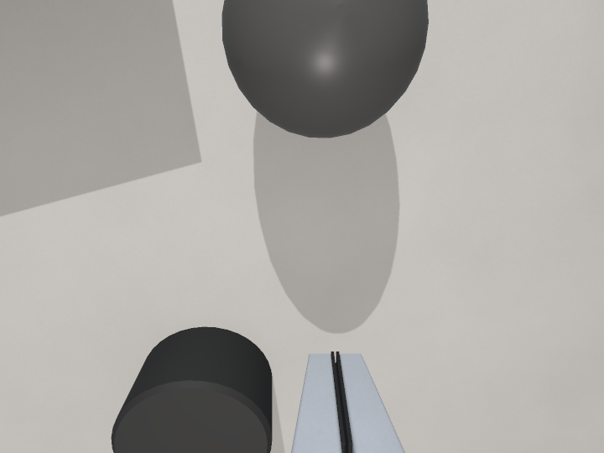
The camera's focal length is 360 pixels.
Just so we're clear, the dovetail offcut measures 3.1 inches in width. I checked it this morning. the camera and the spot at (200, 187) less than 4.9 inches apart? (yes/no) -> Yes
